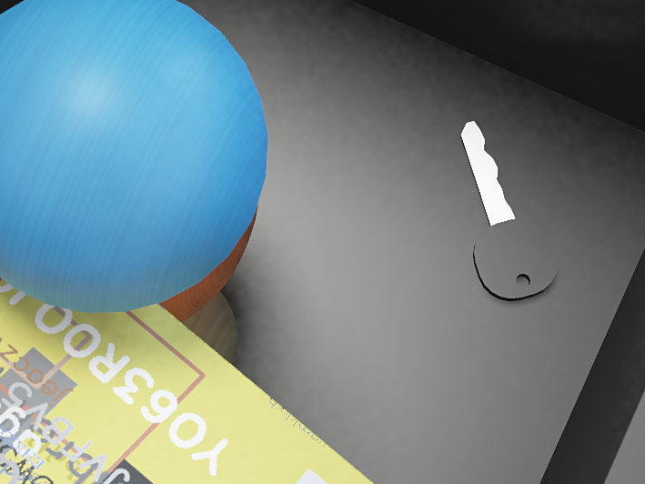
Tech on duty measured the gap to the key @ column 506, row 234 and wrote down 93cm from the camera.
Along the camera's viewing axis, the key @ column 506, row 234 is 93cm out.
